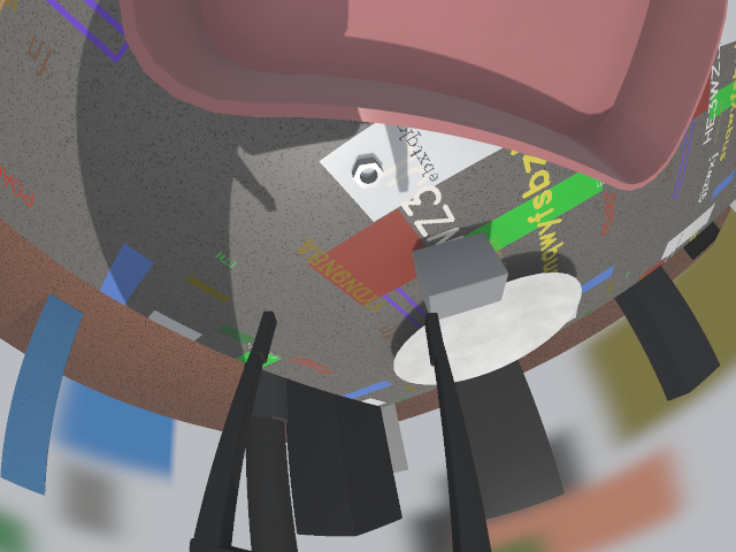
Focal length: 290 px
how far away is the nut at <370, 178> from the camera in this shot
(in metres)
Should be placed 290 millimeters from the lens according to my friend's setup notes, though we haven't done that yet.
Around 0.169 m
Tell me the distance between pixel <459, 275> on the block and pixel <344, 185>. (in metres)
Around 0.102 m
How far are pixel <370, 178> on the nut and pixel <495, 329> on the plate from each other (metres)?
Around 0.285 m
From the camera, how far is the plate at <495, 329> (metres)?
Around 0.359 m
